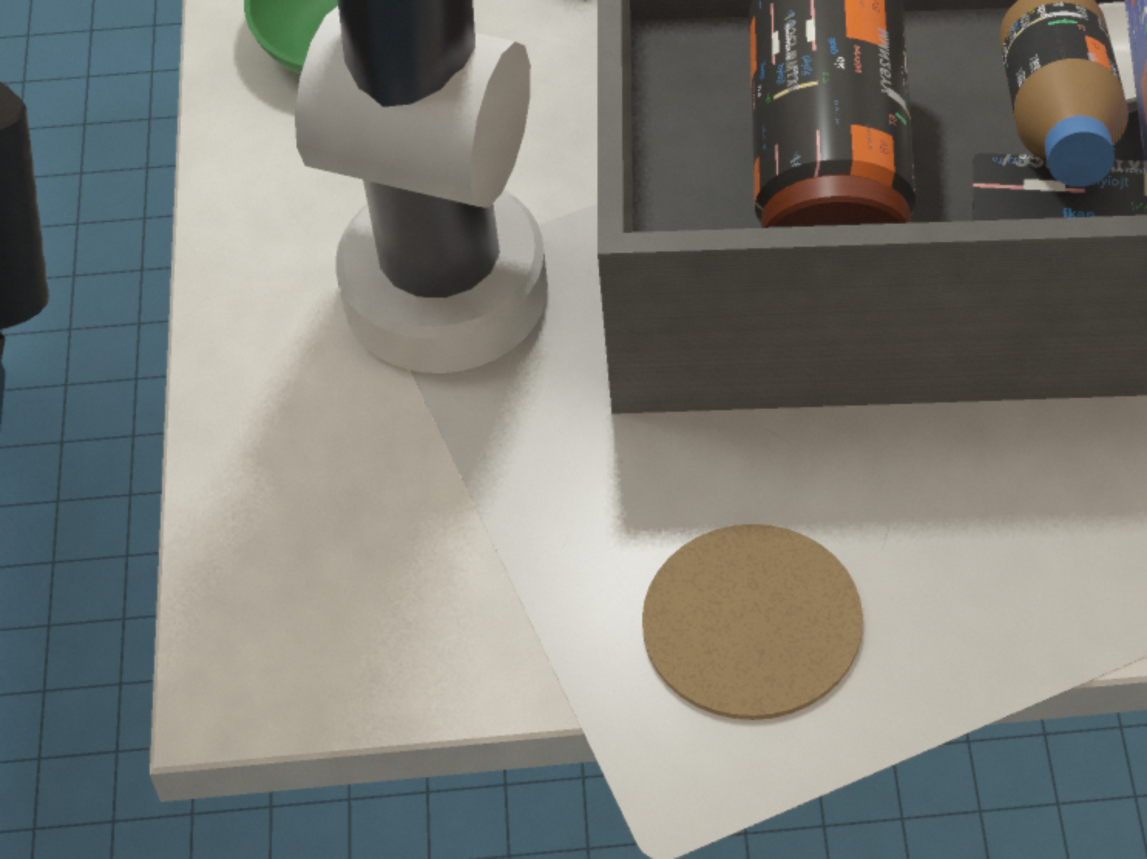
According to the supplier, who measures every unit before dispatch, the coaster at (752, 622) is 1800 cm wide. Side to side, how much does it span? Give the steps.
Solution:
1800 cm can't be right, so I'll go by the picture.
Distance: about 115.4 cm
Opposite edges: (642, 622), (862, 622)
Apparent size = 862 - 642 = 220 px
Focal length: about 2640 px
Physical size = distance * apparent size / focal length = 115.4 * 220 / 2640 = 9.6 cm
